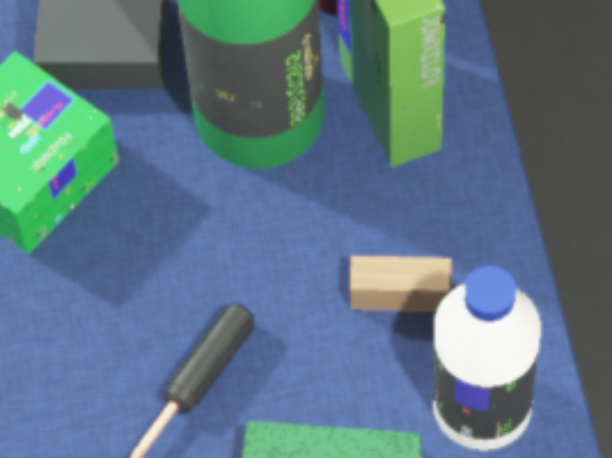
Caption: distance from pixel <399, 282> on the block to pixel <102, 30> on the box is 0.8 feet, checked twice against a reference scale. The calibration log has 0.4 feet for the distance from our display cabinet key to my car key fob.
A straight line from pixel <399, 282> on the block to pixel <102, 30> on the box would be 0.8 feet long.
